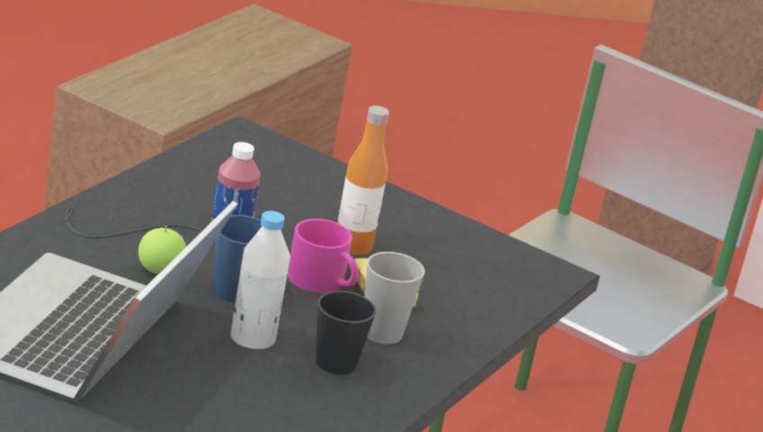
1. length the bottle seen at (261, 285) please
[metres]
approx. 0.2 m
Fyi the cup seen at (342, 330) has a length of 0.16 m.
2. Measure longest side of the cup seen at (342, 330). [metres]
0.16 m
